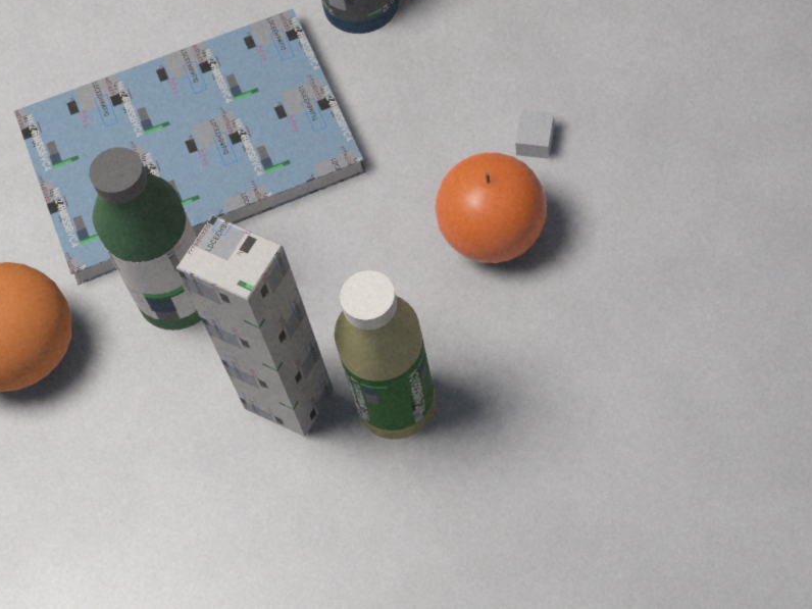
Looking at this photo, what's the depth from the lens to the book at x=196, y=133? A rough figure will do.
112cm.
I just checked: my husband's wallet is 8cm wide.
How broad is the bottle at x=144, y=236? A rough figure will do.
5cm.
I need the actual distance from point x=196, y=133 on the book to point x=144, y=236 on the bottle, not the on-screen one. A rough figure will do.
17cm.
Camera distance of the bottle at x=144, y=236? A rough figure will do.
97cm.
